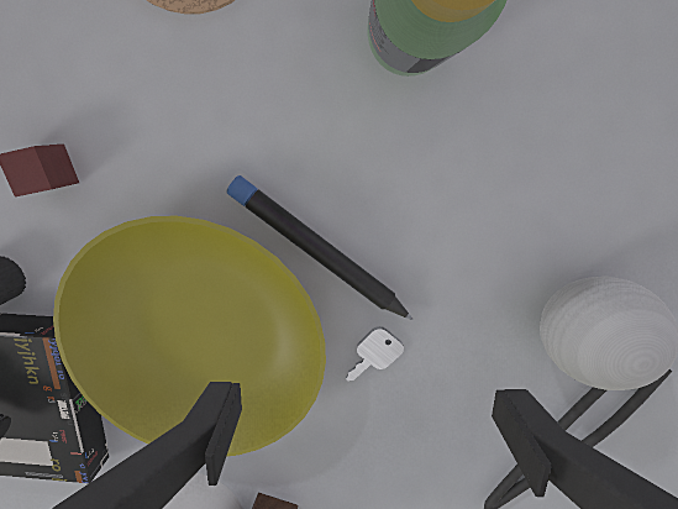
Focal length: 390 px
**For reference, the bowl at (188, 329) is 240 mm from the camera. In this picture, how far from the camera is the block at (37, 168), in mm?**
That's 191 mm.

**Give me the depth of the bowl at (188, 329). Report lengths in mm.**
The camera is 240 mm from the bowl at (188, 329).

